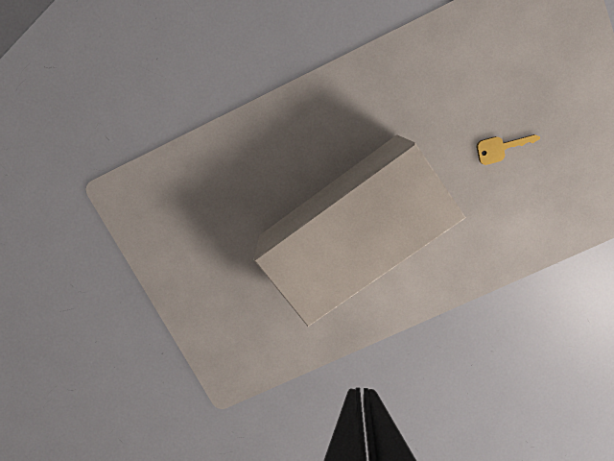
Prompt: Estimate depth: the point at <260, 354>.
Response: Close to 44.5 cm.

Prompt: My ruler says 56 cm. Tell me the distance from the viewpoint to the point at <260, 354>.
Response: 56 cm, going by the figure you gave.

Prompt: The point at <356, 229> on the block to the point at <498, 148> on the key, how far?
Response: It comes to 17.4 cm.

